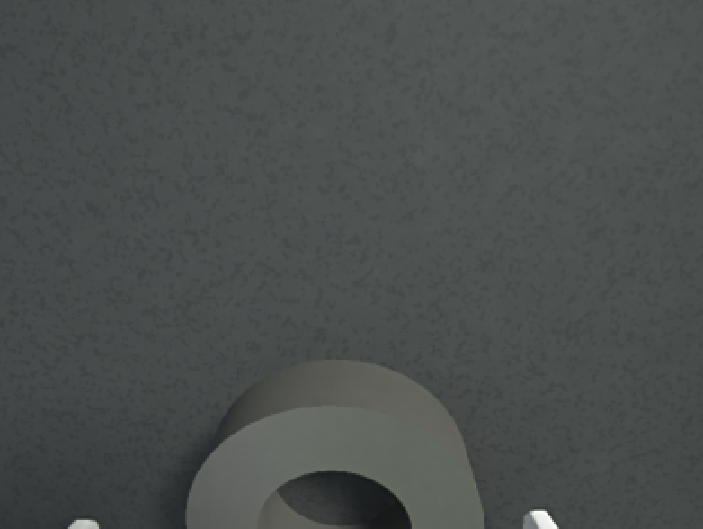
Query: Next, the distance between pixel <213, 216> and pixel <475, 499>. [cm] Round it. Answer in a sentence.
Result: The Euclidean distance from pixel <213, 216> to pixel <475, 499> measures 8 centimetres.
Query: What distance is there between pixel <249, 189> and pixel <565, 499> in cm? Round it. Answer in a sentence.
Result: Taking depth into account, pixel <249, 189> and pixel <565, 499> are 10 centimetres apart.
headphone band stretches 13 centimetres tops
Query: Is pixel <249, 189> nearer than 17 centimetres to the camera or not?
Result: yes
